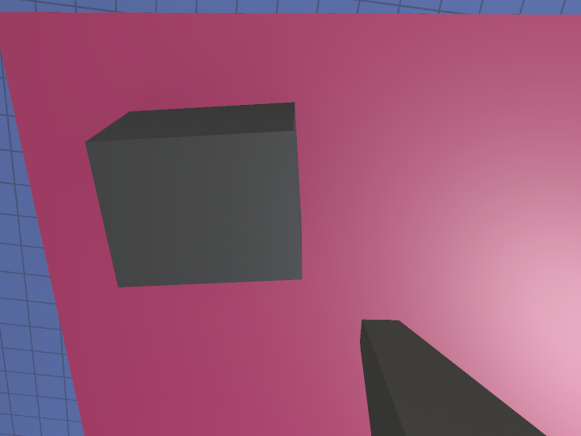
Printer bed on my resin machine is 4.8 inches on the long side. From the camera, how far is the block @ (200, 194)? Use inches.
6.1 inches
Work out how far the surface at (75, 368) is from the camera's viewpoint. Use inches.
9.3 inches
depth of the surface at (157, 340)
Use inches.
9 inches
